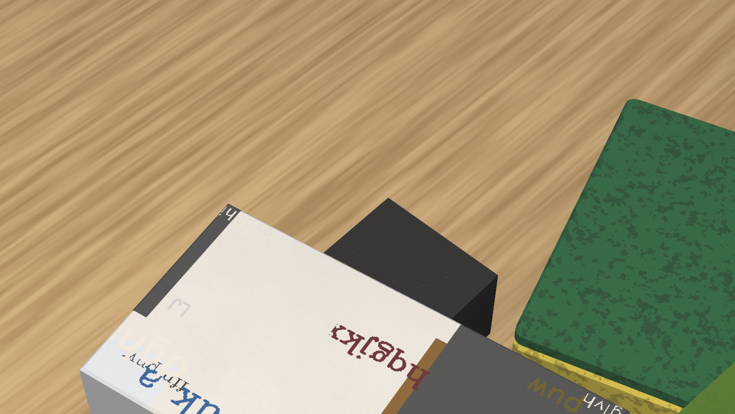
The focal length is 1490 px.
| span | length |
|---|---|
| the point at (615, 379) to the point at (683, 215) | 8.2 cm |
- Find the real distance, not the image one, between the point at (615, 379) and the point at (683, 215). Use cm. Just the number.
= 8.2
